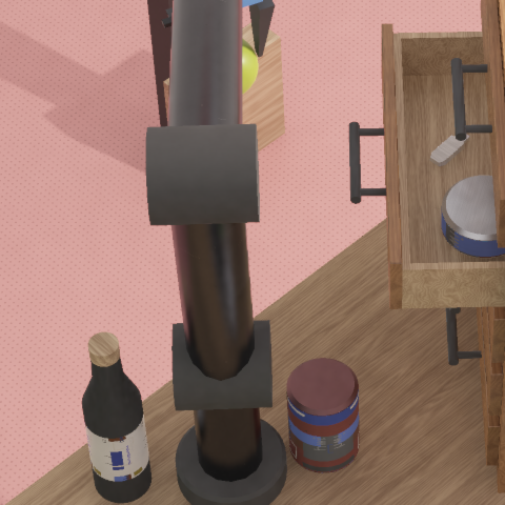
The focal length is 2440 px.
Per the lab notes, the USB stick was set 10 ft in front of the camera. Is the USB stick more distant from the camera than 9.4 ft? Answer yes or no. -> Yes.
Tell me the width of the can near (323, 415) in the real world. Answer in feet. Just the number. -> 0.3
